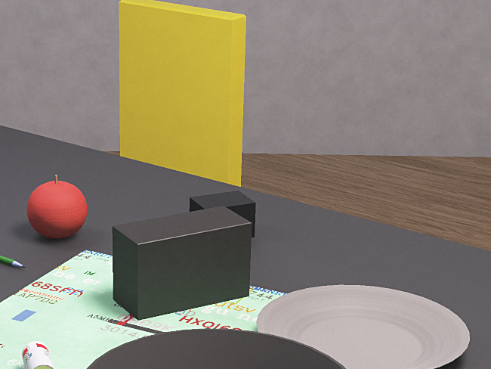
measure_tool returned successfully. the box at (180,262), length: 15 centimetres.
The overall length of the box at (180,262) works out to 15 centimetres.
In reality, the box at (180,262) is 10 centimetres wide.
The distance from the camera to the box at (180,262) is 133 centimetres.
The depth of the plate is 130 centimetres.
